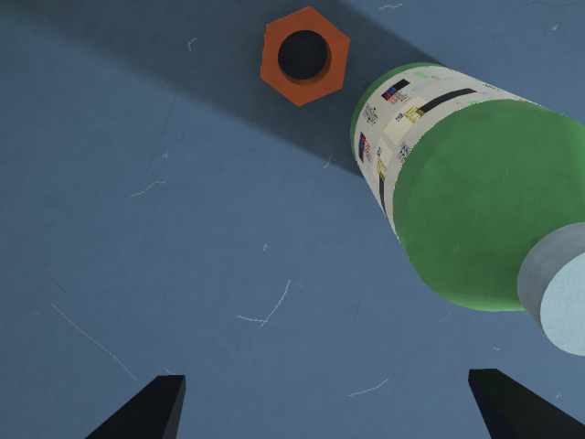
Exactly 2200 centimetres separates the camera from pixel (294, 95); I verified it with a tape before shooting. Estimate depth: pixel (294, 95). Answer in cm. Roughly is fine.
That 2200 centimetres doesn't fit this picture. I'd estimate 26 centimetres.
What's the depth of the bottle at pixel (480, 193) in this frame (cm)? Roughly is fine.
Approximately 16 centimetres
